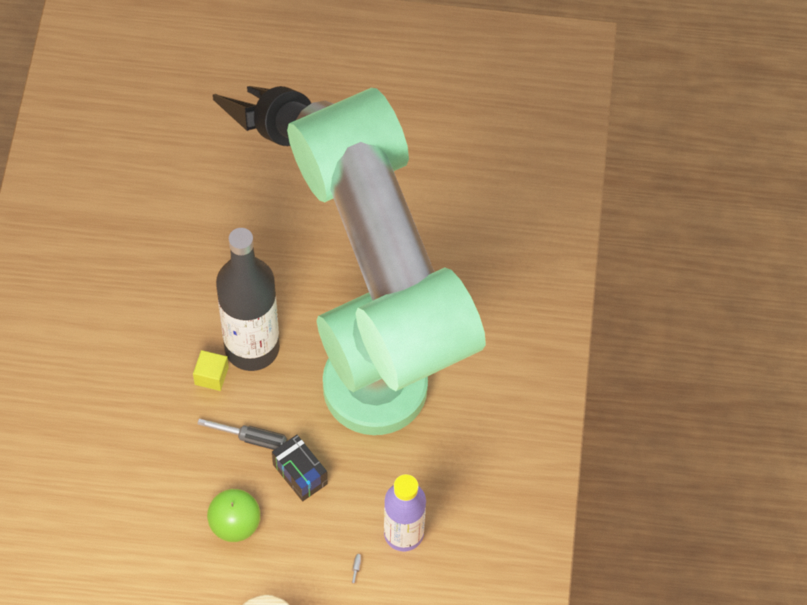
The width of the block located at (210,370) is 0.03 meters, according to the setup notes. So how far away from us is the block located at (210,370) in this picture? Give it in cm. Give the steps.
True span = 3.0 cm (given)
Edges: (195, 366), (226, 374)
Span in pixels = √((226 - 195)² + (374 - 366)²) = 32 px
Focal length ≈ 2120 px
Depth = focal length · true span / span in pixels = 2120 · 3.0 / 32 = 198.8 cm
